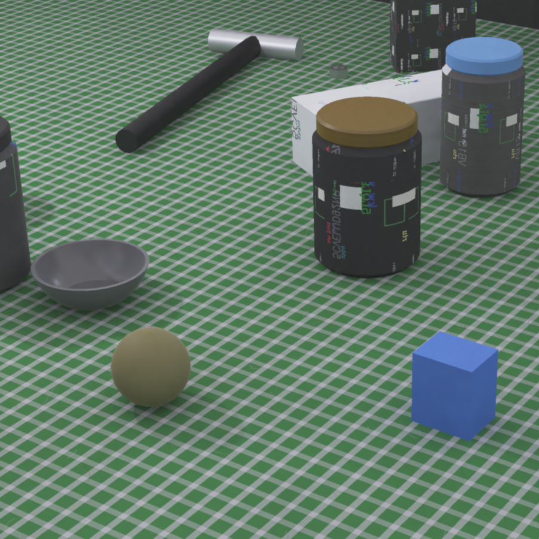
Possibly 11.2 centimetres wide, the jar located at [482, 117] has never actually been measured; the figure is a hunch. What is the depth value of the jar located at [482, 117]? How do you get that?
Actual span ≈ 7.4 cm
Edge pixels: (440, 116), (523, 118)
Span in the image = √((523 - 440)² + (118 - 116)²) = 83 px
Focal length ≈ 1450 px
Distance = focal length × actual span / span in the image = 1450 × 7.4 / 83 = 129.3 cm
